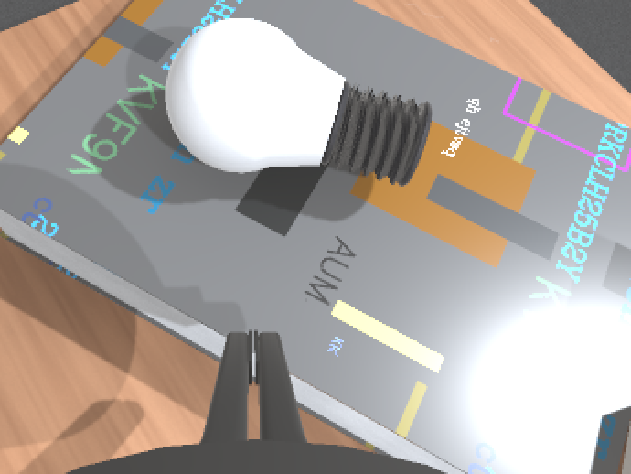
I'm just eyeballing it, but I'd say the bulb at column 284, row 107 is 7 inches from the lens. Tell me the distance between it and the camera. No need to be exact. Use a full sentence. Measured from the camera, the bulb at column 284, row 107 is 6 inches away.
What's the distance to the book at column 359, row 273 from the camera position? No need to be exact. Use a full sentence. In camera coordinates, the book at column 359, row 273 has a depth of 7 inches.
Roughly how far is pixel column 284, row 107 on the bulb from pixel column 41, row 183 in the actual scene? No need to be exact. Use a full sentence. Measured in 3D, the distance from pixel column 284, row 107 on the bulb to pixel column 41, row 183 is 3 inches.
